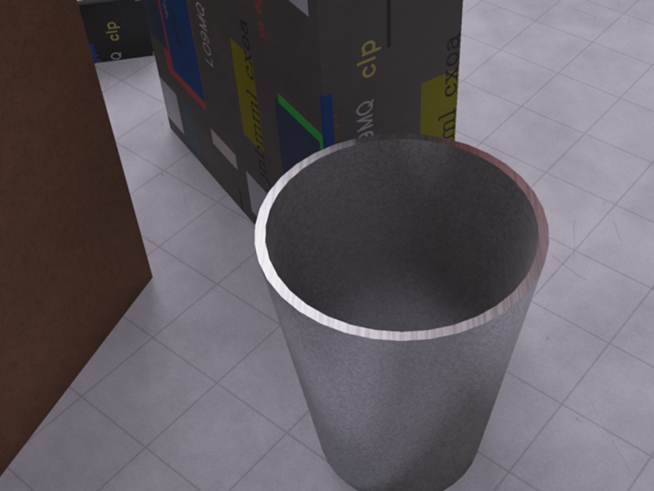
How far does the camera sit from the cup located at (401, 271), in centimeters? roughly 34.1 cm
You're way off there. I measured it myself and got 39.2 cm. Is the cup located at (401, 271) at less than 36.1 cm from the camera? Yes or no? no
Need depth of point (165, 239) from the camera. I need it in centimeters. roughly 49.8 cm
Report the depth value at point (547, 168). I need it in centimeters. roughly 52.2 cm
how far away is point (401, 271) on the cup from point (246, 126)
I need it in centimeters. roughly 11.1 cm
